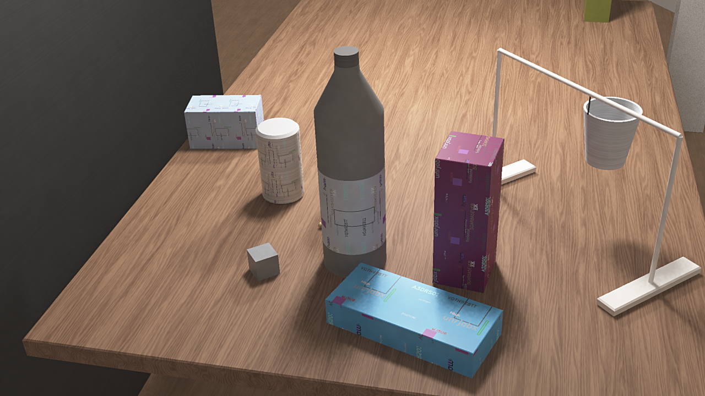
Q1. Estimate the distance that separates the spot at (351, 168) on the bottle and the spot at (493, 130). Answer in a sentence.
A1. It's about 326 mm.

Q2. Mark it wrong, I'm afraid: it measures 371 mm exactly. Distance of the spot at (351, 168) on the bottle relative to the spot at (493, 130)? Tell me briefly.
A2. Straight line: 371 mm.

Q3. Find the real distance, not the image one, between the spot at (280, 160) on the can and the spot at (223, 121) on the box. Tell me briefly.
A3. Straight line: 253 mm.

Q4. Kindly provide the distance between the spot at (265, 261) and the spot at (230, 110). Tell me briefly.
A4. 441 mm

